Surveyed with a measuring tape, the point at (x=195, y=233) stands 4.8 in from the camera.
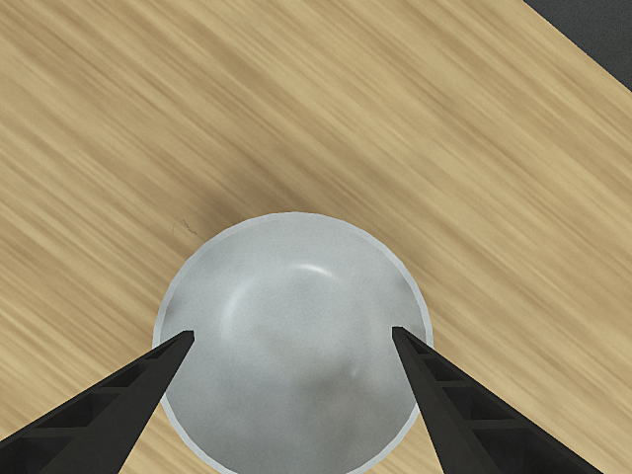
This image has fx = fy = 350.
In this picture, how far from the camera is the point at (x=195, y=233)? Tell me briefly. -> Measured from the camera, the point at (x=195, y=233) is 4.8 in away.
